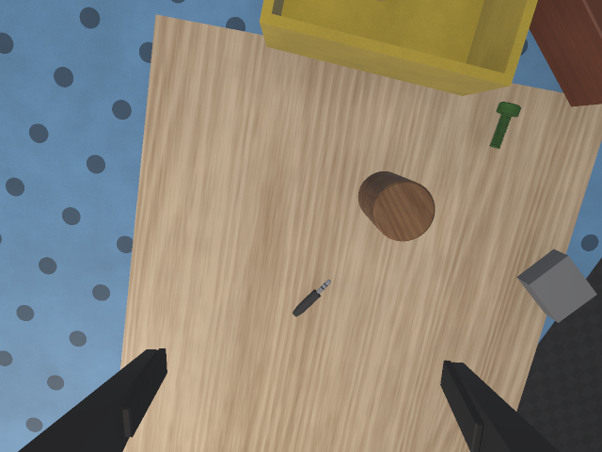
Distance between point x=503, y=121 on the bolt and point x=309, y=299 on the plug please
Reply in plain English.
19.1 centimetres

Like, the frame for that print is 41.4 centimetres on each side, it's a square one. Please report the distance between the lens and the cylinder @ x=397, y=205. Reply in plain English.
Maybe 26.3 centimetres.

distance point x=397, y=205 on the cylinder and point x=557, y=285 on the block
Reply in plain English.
Somewhere around 15.8 centimetres.

